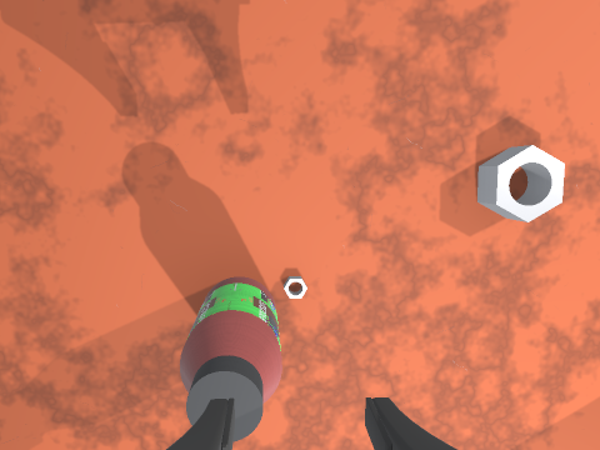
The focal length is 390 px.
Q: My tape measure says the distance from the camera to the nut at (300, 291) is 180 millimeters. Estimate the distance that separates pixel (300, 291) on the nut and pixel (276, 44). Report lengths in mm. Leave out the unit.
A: 110
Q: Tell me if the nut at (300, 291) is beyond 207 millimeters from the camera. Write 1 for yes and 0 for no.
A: 0
